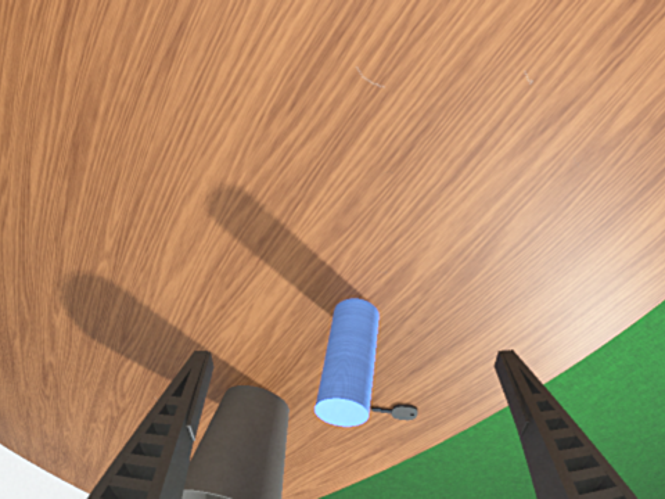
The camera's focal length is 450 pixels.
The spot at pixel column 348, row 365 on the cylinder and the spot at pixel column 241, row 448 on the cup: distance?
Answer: Just about 13.8 centimetres.
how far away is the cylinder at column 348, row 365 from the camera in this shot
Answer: It's 24.5 centimetres away.
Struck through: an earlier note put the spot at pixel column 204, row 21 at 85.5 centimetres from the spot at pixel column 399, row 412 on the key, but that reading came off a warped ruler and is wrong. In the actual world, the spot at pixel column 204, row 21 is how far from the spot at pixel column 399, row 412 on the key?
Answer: 32 centimetres or so.
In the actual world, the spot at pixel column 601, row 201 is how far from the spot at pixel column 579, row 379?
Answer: approx 165.1 centimetres
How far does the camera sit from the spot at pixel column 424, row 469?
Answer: About 216.3 centimetres from the camera.
